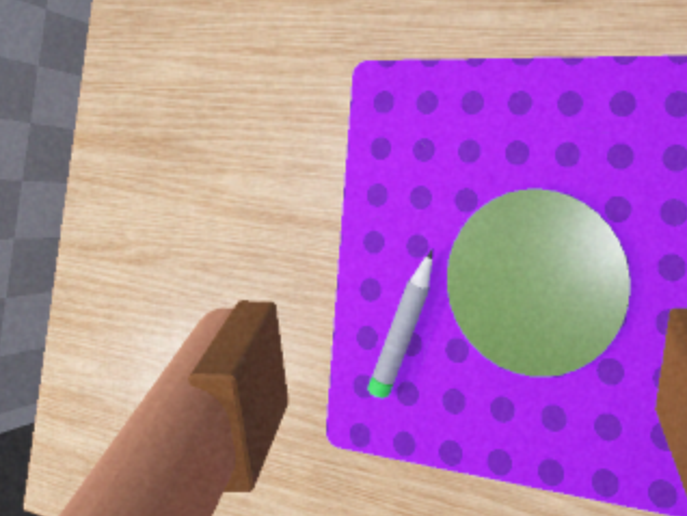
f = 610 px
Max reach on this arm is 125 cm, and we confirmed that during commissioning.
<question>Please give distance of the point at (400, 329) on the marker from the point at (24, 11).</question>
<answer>about 49.1 cm</answer>
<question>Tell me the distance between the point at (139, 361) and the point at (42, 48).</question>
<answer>about 34.8 cm</answer>
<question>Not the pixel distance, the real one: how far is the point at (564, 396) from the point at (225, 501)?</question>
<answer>about 23.1 cm</answer>
